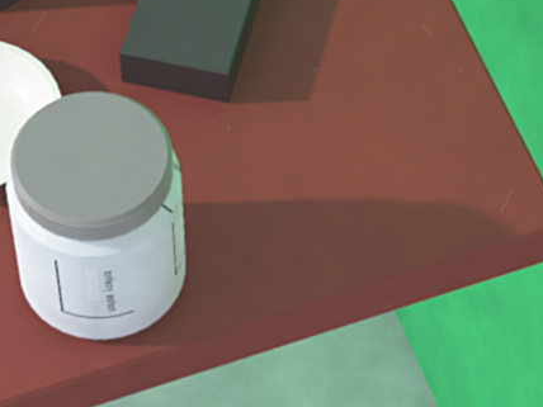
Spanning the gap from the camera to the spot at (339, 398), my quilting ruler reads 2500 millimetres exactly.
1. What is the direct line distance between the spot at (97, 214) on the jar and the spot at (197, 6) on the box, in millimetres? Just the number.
229
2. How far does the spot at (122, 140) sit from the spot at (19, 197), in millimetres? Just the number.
63
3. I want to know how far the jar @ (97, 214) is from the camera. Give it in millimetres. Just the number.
1324
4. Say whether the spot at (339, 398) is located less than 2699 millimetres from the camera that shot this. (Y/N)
Y.
